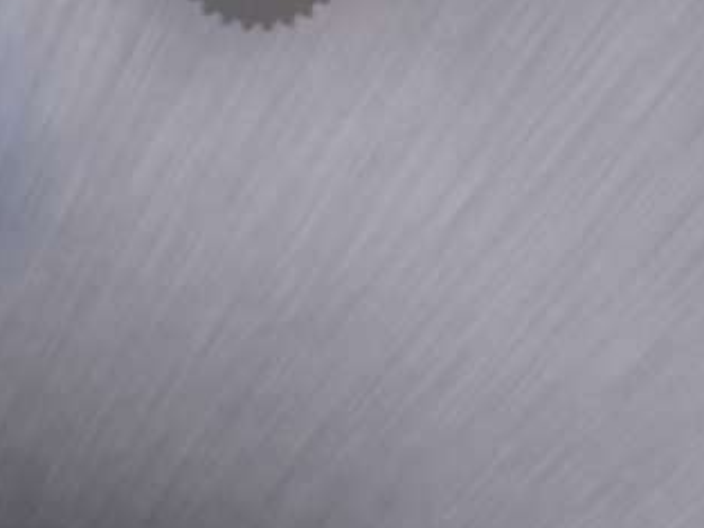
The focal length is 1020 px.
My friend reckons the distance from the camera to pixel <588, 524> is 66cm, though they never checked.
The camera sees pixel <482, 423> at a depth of 26cm.
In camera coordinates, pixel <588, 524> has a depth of 29cm.
